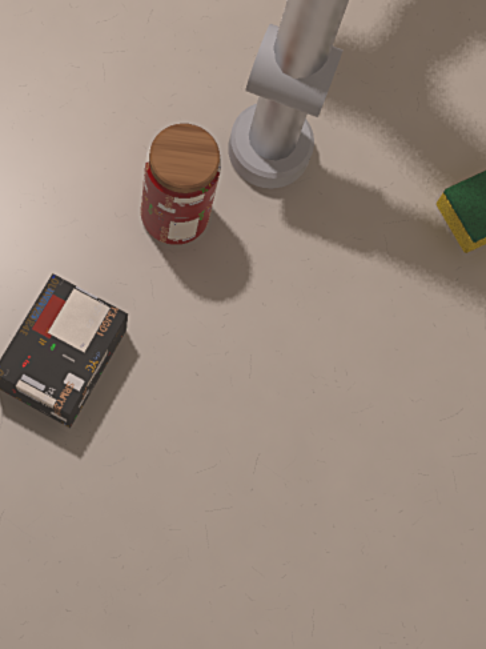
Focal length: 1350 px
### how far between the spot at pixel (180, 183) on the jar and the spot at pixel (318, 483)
31.4cm.

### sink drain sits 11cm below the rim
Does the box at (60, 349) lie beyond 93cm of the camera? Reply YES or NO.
YES.

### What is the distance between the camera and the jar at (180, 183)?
118.9cm.

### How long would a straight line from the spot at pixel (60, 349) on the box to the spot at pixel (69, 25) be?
36.9cm.

